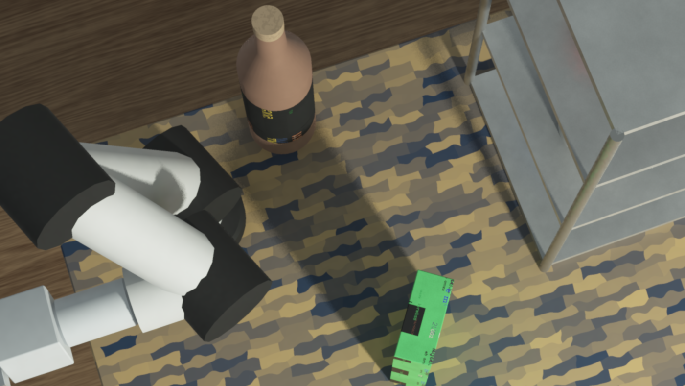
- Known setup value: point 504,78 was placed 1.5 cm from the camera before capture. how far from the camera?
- Roughly 1.5 m. The 1.5 cm figure must have the wrong number or unit.
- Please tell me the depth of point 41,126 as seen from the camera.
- Somewhere near 1.2 m.
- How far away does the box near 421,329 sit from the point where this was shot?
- Estimated at 1.5 m.
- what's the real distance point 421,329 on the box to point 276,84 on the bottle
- That's roughly 0.3 m.
